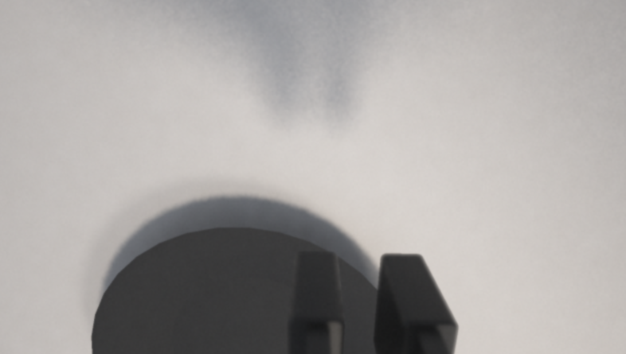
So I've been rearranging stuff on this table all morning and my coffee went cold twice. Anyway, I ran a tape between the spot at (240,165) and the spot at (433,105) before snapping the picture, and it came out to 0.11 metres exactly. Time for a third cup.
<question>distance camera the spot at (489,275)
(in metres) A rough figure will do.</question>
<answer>0.23 metres</answer>
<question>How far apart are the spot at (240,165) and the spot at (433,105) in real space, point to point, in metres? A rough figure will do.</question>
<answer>0.11 metres</answer>
